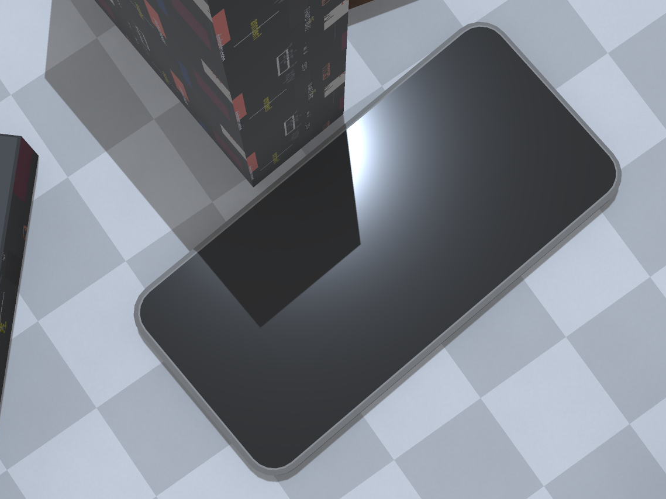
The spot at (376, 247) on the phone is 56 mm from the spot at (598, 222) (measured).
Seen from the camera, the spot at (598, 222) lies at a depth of 355 mm.
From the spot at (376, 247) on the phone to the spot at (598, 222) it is 56 mm.
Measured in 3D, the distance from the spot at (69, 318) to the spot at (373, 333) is 75 mm.
